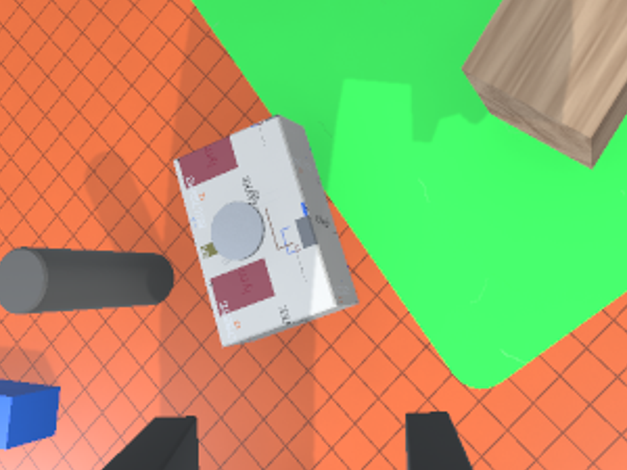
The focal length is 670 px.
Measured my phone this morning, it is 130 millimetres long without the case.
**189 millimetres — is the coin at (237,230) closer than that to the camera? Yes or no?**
No.

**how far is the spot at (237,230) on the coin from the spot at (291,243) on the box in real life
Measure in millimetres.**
23

